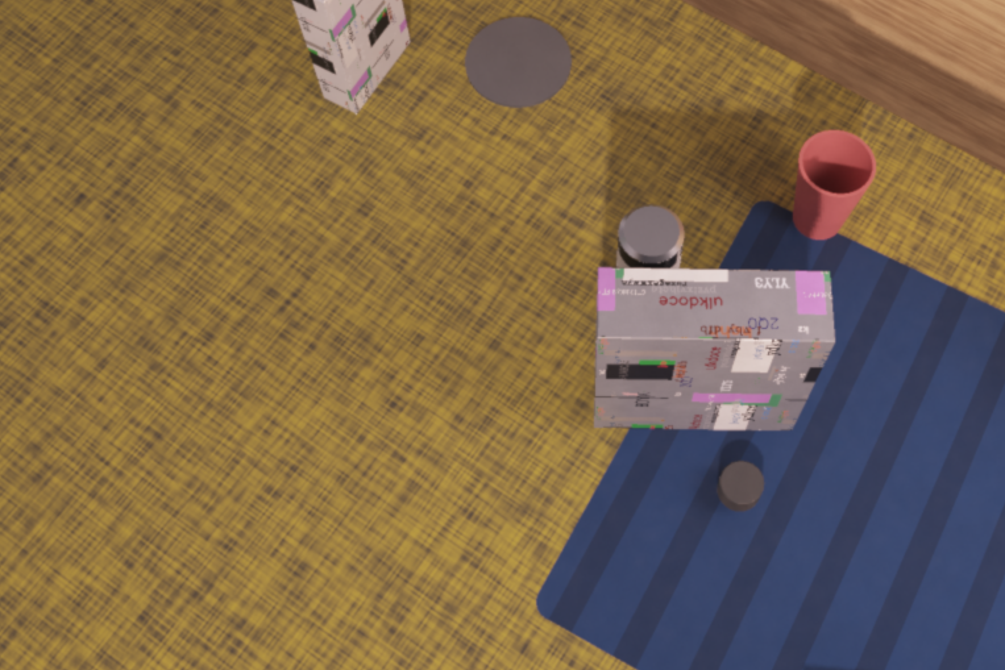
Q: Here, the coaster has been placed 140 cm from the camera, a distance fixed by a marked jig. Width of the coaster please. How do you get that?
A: Distance ≈ 140.0 cm (from the question)
Endpoints: (465, 62), (570, 62)
Size in pixels = 570 - 465 = 105 px
Focal length ≈ 1260 px
True size = distance · size in pixels / focal length = 140.0 · 105 / 1260 = 11.7 cm
